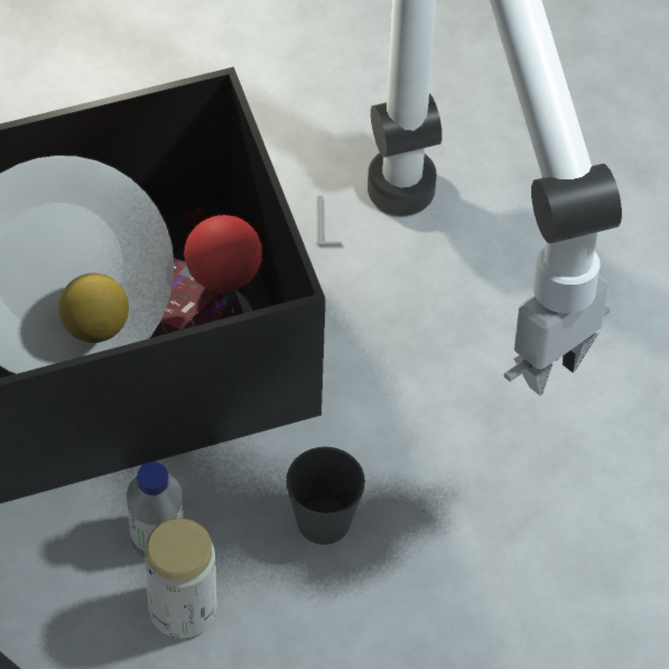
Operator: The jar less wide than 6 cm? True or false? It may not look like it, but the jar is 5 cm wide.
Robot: true
